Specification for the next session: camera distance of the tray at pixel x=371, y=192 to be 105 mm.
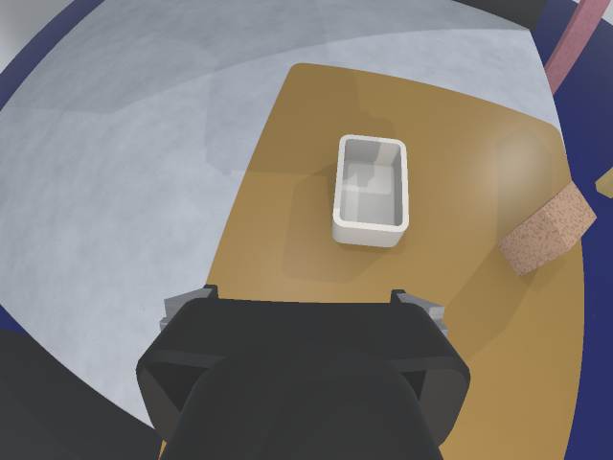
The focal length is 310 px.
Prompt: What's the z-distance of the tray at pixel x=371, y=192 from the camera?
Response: 308 mm

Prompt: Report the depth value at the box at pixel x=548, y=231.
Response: 206 mm

